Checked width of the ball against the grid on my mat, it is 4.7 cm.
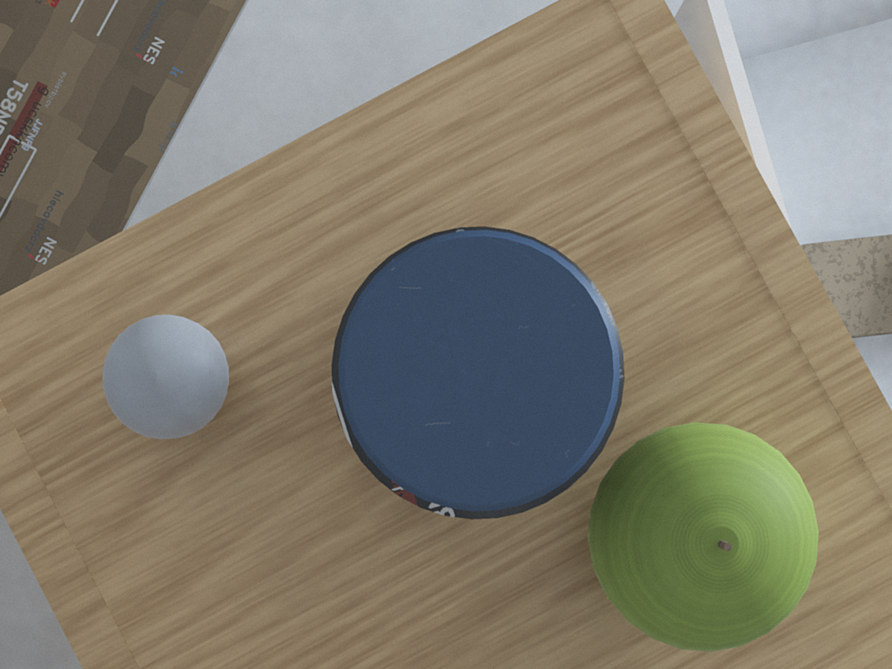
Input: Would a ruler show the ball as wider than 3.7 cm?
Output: yes
